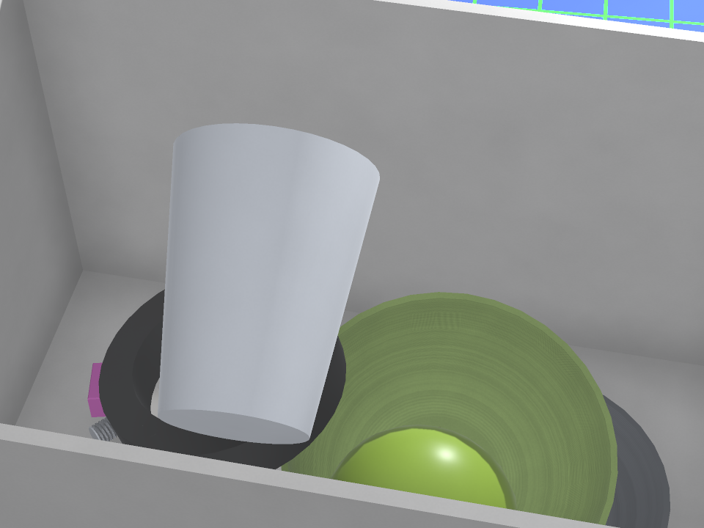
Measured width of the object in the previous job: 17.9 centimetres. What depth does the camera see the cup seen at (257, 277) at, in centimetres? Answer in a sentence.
Seen from the camera, the cup seen at (257, 277) lies at a depth of 59.2 centimetres.
